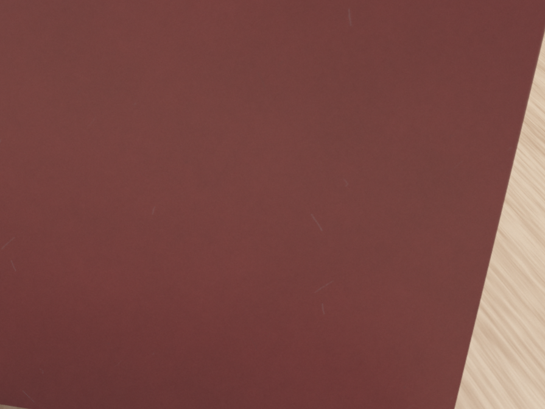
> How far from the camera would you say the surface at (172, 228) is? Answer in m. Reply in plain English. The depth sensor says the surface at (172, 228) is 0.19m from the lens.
The camera is separated from the surface at (172, 228) by 0.19m.
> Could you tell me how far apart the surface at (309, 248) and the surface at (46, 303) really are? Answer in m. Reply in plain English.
Taking depth into account, the surface at (309, 248) and the surface at (46, 303) are 0.064m apart.
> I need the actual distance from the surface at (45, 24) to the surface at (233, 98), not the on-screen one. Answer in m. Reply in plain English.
The surface at (45, 24) and the surface at (233, 98) are 0.036m apart.
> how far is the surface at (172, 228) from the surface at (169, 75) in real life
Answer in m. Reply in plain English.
The surface at (169, 75) and the surface at (172, 228) are 0.036m apart.
